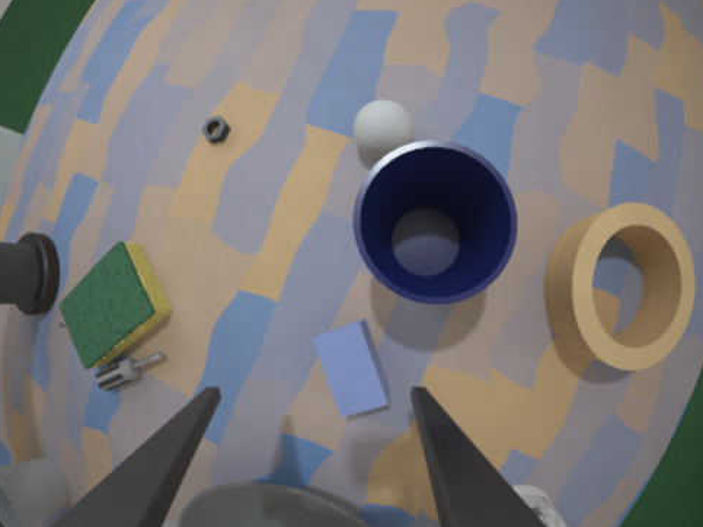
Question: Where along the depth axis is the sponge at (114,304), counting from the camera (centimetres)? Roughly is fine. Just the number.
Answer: 25

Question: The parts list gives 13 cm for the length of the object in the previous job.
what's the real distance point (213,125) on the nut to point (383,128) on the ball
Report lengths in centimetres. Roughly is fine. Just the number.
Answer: 15

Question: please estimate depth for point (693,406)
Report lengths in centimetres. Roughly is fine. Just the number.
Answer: 97

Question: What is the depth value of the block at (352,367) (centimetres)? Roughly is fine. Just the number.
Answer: 22

